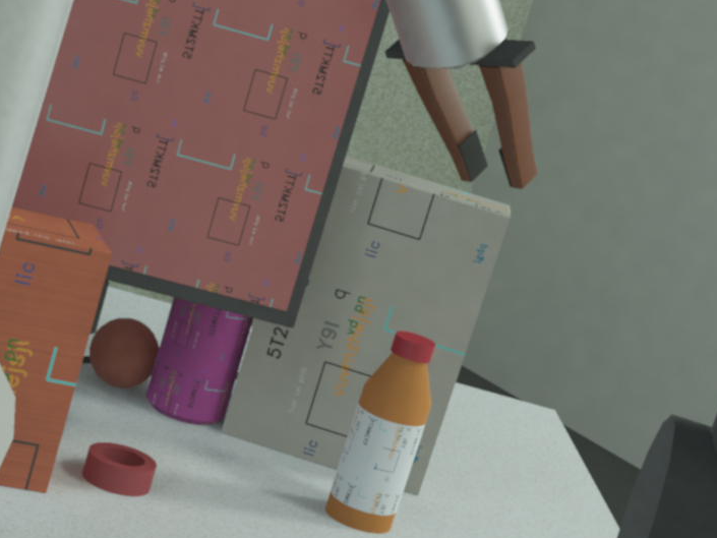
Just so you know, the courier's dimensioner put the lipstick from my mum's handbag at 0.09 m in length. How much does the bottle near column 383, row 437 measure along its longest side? 0.15 m
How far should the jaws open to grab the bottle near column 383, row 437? 0.05 m
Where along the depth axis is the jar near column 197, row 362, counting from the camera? 1.41 m
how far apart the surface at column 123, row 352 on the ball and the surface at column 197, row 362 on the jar 0.07 m
